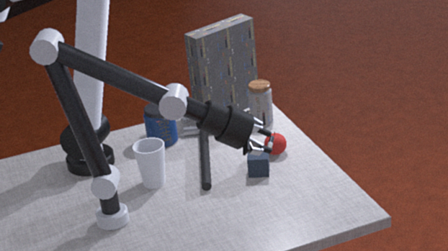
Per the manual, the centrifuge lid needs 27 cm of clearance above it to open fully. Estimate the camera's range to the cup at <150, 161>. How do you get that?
Physical size: about 6.5 cm
Edges: (138, 164), (164, 162)
Size in the image = sqrt((164 - 138)^2 + (164 - 162)^2) = 26 px
Focal length: about 810 px
Distance = focal length * physical size / size in the image = 810 * 6.5 / 26 = 202.5 cm
